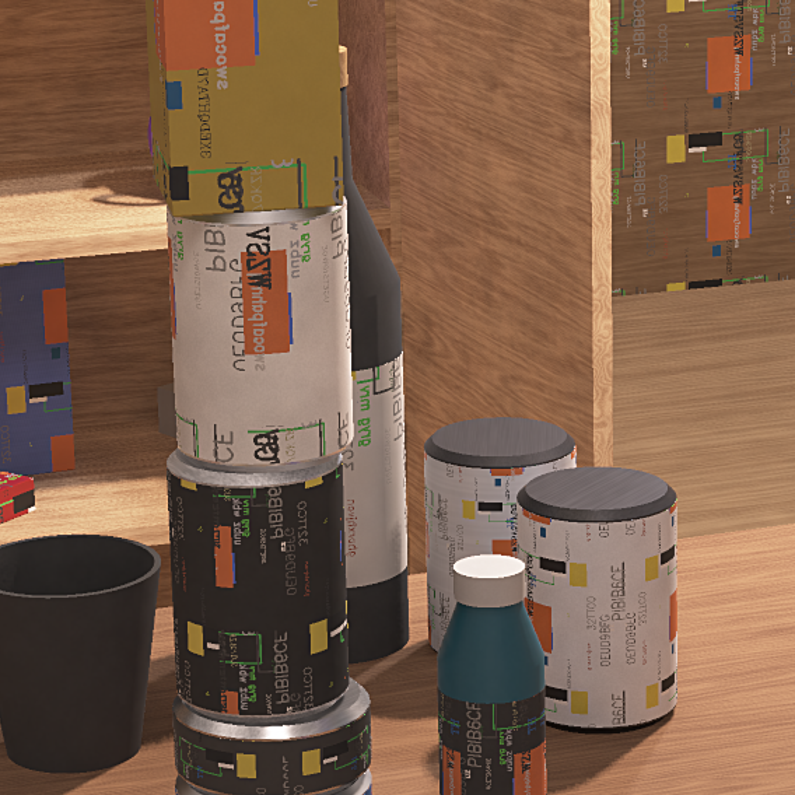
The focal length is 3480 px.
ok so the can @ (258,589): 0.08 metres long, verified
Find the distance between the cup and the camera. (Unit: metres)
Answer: 1.17
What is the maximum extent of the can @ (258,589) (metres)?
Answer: 0.08
